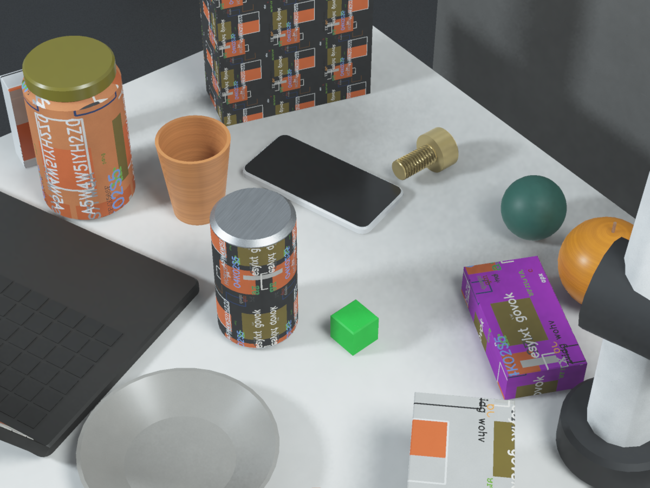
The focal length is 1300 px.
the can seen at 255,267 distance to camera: 98.3 cm.
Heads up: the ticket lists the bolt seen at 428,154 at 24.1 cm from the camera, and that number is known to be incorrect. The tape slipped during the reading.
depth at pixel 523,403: 101.4 cm.
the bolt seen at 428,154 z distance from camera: 118.9 cm.
